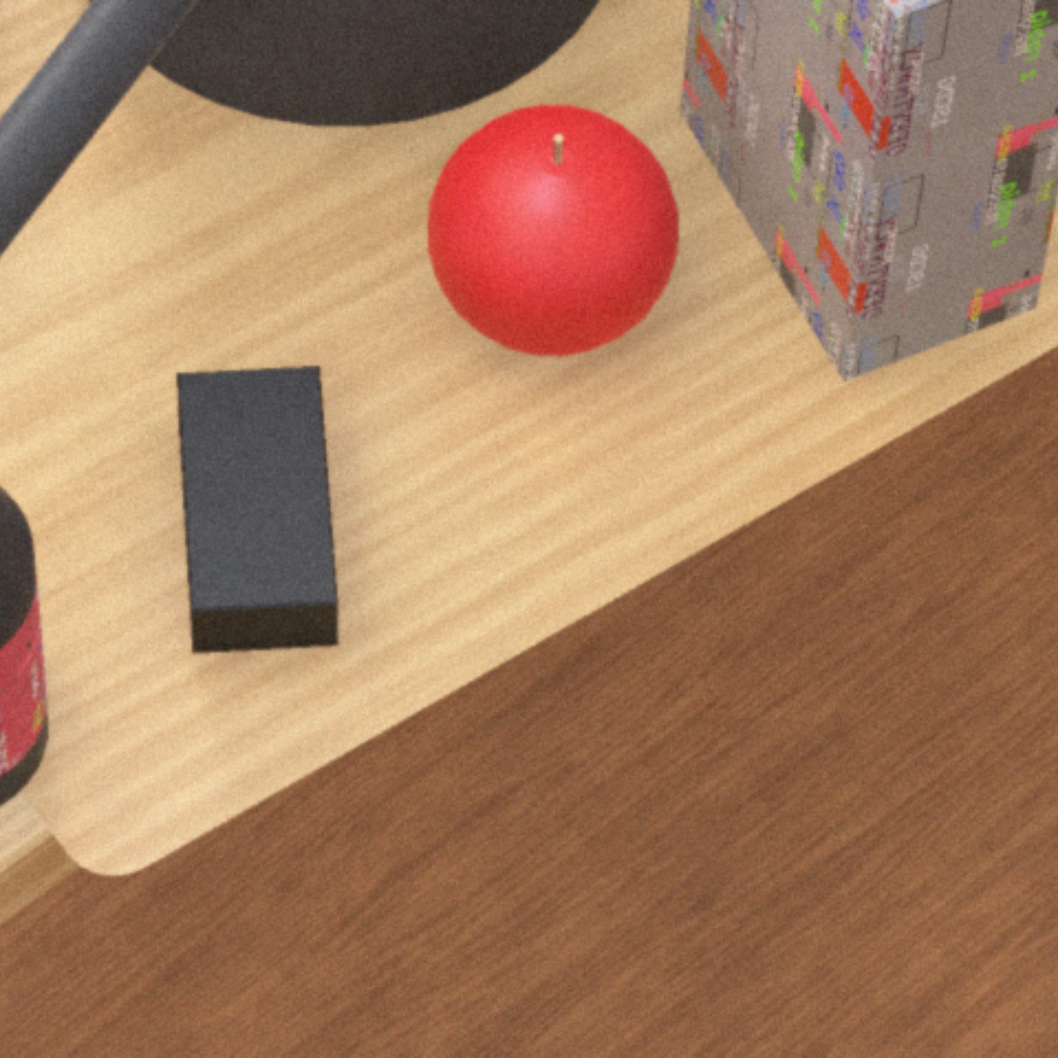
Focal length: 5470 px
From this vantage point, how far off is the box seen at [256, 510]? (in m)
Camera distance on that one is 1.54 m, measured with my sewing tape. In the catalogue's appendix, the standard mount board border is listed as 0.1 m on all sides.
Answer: 1.54 m.
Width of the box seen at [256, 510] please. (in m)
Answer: 0.04 m.
